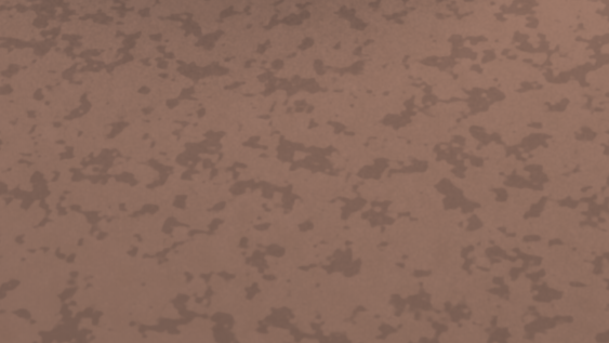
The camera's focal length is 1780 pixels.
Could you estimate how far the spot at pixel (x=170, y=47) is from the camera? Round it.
It's roughly 0.25 m from the lens.
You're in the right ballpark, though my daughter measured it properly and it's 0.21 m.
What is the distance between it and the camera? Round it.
It's 0.21 m away.
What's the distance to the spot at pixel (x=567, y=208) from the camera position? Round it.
That's 0.19 m.
